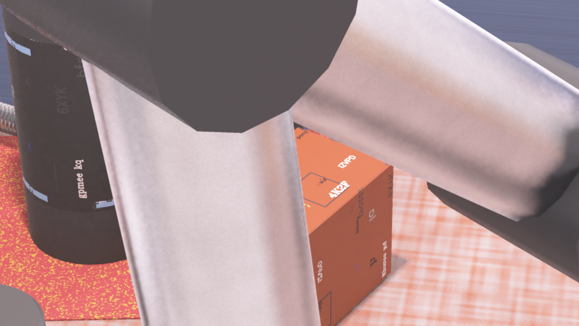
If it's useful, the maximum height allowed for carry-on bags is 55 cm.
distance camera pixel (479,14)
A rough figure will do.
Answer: 142 cm
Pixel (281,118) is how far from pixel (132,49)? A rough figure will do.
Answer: 8 cm
